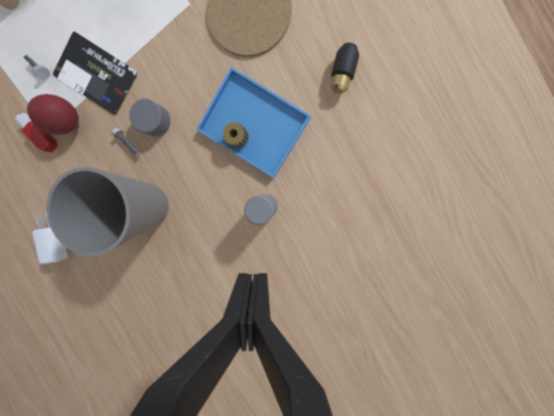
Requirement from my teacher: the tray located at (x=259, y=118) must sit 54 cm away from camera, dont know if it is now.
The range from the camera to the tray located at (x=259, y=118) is 25 cm.
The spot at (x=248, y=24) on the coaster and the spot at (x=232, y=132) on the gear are 11 cm apart.
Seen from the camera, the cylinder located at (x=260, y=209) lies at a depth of 21 cm.
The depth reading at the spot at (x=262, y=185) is 26 cm.
